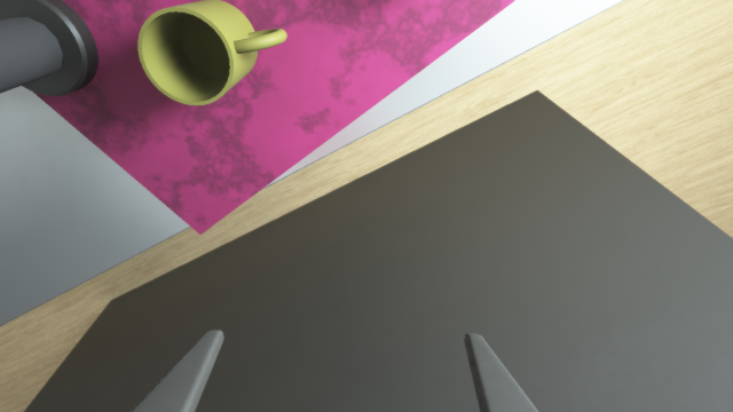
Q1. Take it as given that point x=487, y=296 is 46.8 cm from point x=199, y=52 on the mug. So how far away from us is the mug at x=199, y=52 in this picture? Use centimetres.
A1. 35.4

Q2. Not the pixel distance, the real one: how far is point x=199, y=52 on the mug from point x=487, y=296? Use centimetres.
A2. 46.8

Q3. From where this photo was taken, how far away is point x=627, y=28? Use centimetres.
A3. 93.6

